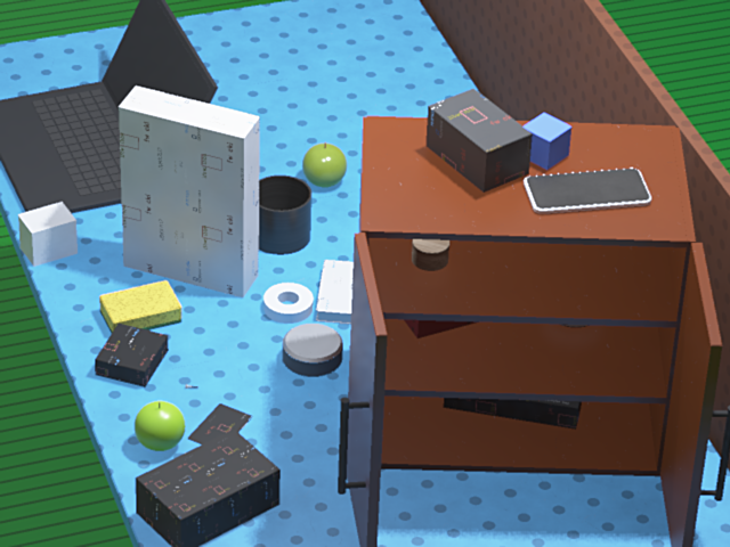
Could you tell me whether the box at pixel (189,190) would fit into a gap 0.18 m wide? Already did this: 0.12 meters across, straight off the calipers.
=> yes
